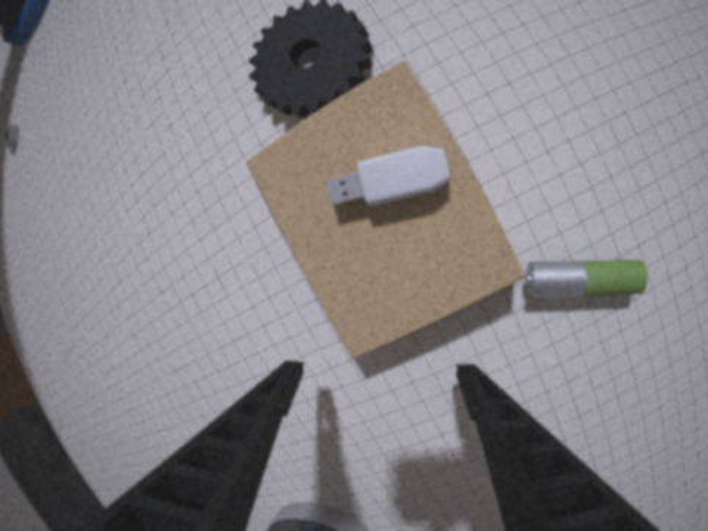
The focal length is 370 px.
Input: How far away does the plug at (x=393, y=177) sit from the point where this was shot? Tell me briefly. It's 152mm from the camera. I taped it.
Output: 152mm from the camera.
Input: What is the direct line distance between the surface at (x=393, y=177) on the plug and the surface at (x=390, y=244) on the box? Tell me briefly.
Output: Straight line: 34mm.
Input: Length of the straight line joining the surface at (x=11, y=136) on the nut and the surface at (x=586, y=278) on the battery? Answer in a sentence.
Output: I get 581mm.
